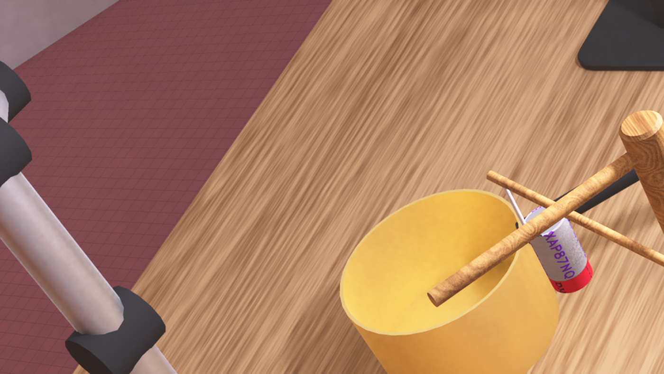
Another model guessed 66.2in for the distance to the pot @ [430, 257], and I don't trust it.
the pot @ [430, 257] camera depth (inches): 57.4
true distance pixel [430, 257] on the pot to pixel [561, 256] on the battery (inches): 20.9
